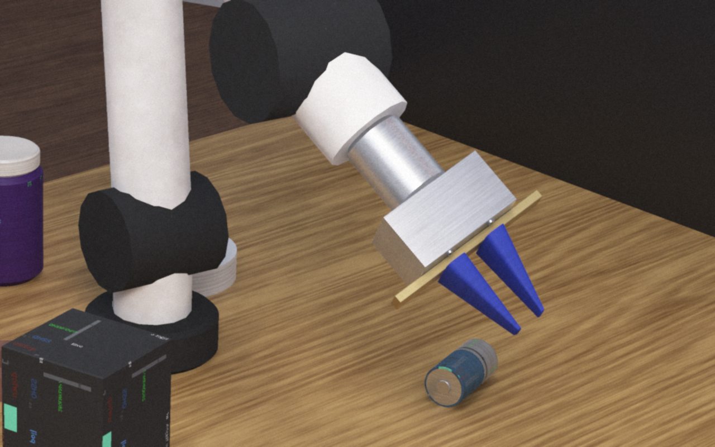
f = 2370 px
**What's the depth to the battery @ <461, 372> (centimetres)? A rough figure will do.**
Approx. 178 cm

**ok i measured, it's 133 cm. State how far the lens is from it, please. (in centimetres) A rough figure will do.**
133 cm

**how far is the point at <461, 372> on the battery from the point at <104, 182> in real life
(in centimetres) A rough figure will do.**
Approx. 40 cm

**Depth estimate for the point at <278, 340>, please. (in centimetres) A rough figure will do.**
Approx. 141 cm

